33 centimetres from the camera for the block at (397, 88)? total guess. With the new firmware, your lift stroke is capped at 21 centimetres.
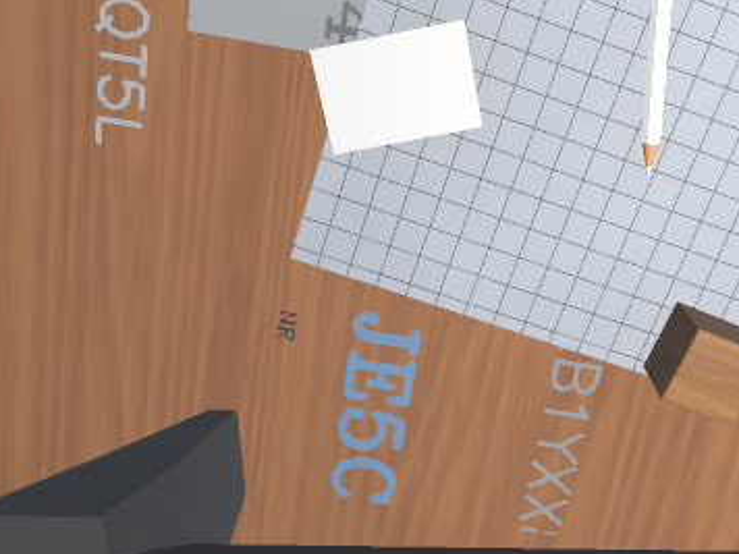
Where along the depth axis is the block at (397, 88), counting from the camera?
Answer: 27.7 centimetres.
